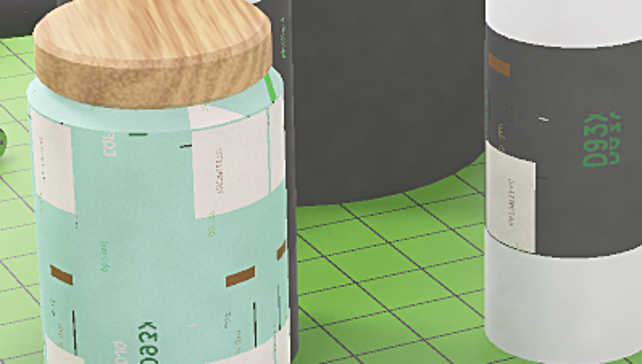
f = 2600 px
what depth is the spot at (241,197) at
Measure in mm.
Maybe 749 mm.
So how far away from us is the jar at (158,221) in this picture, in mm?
Looks like 741 mm.
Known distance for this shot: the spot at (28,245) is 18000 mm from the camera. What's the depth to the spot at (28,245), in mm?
That 18000 mm doesn't fit this picture. I'd estimate 988 mm.
